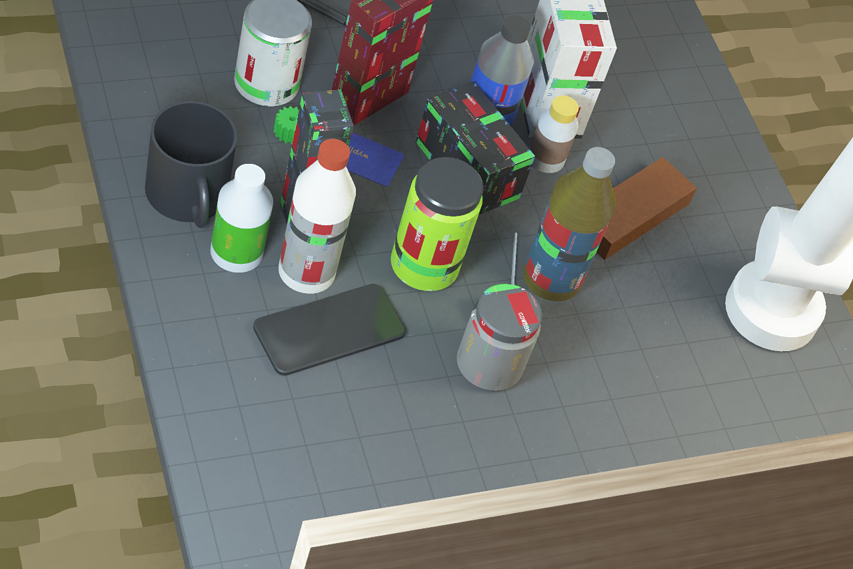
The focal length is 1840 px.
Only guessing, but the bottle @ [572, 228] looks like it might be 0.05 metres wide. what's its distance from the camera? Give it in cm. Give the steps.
True size: about 6.4 cm
Edges: (545, 211), (603, 235)
Size in pixels = sqrt((603 - 545)^2 + (235 - 211)^2) = 63 px
Depth = focal length * true size / size in pixels = 1840 * 6.4 / 63 = 186.9 cm
